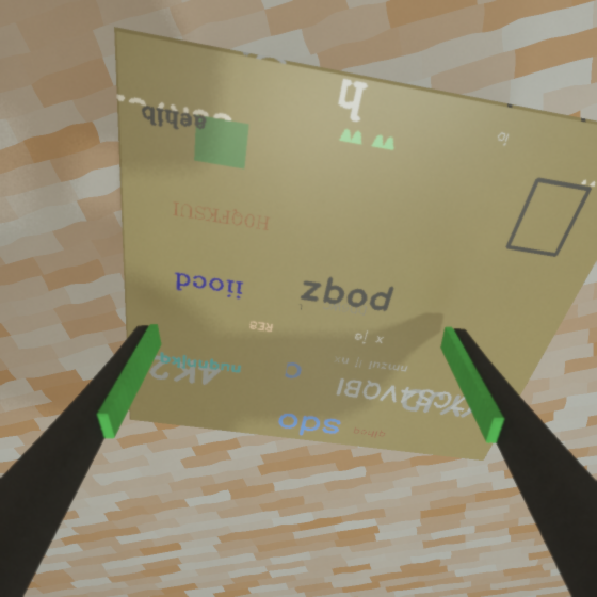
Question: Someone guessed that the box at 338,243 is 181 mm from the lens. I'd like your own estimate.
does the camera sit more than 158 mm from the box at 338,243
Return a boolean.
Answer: False

